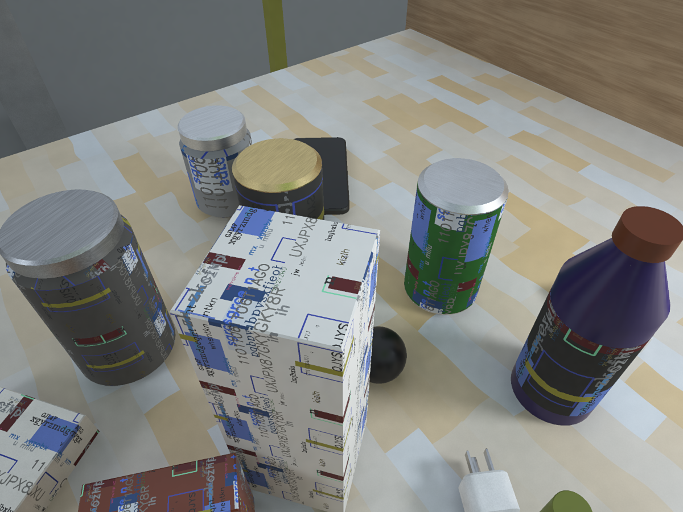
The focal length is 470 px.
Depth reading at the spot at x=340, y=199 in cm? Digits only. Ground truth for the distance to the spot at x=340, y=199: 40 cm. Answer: 40
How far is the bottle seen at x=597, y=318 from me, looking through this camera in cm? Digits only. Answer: 21
